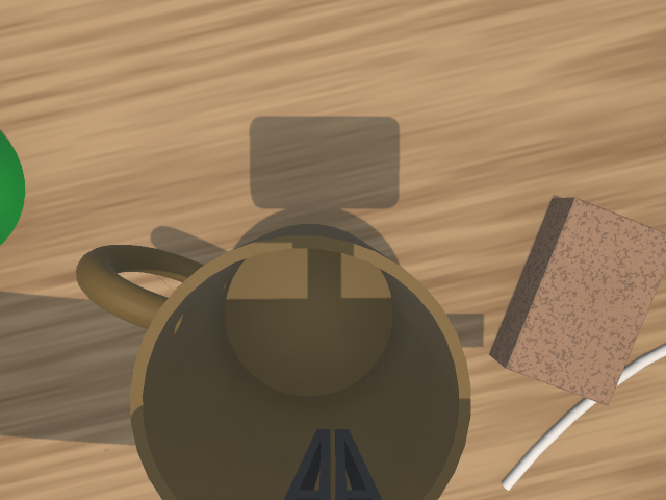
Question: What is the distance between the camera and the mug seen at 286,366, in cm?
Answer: Around 23.3 centimetres

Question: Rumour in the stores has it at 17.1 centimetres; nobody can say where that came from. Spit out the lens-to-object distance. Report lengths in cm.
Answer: Around 23.3 centimetres

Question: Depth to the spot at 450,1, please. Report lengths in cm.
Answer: Around 22.6 centimetres

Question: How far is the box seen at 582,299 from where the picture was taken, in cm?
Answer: Around 21.6 centimetres

